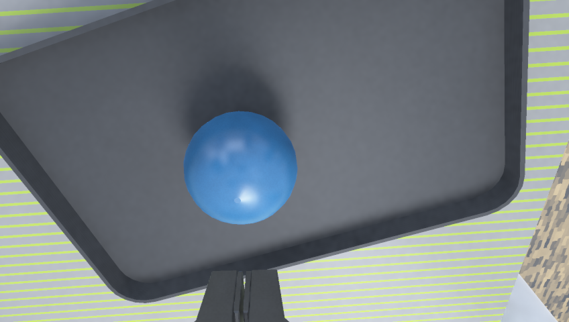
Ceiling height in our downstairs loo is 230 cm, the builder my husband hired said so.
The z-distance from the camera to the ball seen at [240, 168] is 18 cm.
